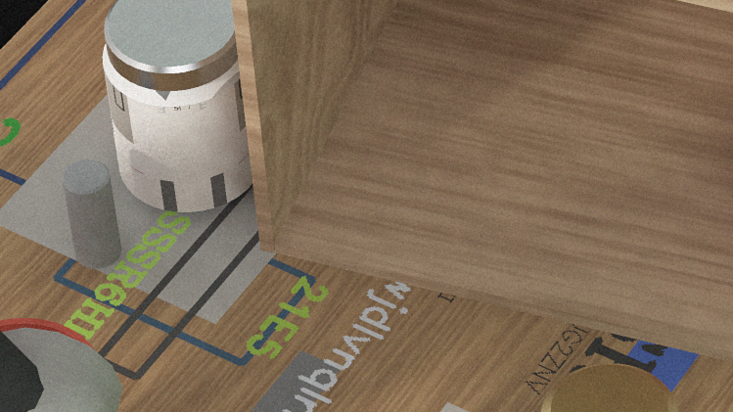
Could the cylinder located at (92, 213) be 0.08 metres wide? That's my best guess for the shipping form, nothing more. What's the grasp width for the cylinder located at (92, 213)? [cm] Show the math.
Depth ~ 163.9 cm
Edge pixels: (68, 218), (115, 210)
Size in the image = sqrt((115 - 68)**2 + (218 - 210)**2) = 48 px
Focal length ~ 3740 px
True size = depth * size in the image / focal length = 163.9 * 48 / 3740 = 2.1 cm
